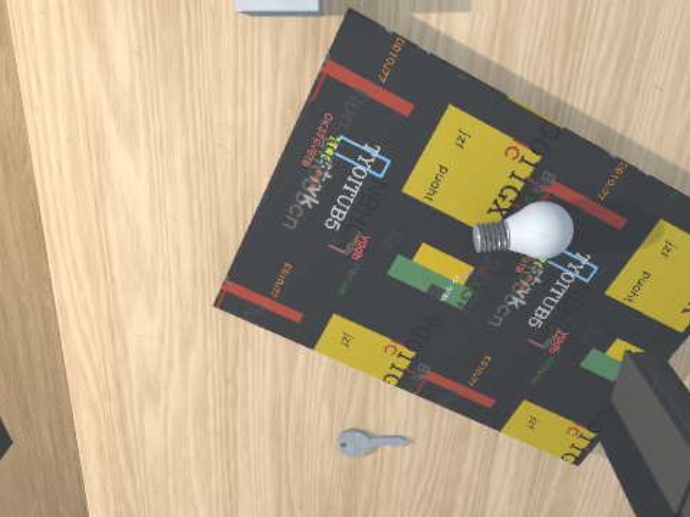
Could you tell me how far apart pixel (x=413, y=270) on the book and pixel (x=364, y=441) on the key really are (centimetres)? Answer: That's roughly 11.6 centimeters.
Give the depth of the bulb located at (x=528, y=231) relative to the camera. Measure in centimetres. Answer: Somewhere near 23 centimeters.
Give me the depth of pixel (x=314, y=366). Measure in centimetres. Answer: I'd estimate 29.8 centimeters.
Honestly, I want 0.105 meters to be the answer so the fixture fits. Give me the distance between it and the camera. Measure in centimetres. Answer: 29.8 centimeters from the camera.
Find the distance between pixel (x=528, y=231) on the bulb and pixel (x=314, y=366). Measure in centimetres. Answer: My estimate is 14 centimeters.
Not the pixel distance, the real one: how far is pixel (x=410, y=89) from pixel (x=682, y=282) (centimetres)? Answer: It comes to 16.7 centimeters.
